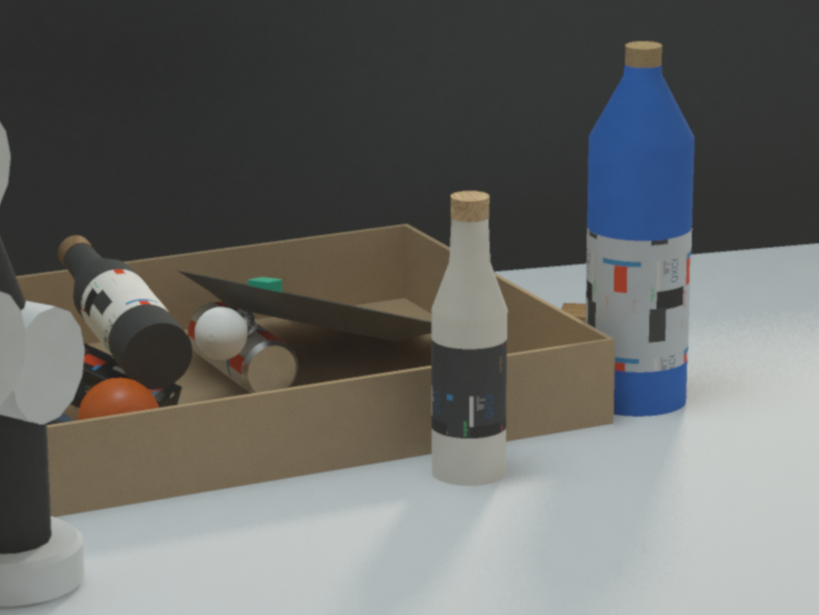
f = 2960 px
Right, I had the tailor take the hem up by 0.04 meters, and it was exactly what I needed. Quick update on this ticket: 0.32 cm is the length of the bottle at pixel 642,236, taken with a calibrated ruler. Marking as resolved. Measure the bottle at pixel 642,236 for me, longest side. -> Roughly 0.32 meters. The 0.32 cm figure must have the wrong number or unit.
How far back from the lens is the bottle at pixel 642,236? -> 2.46 meters.
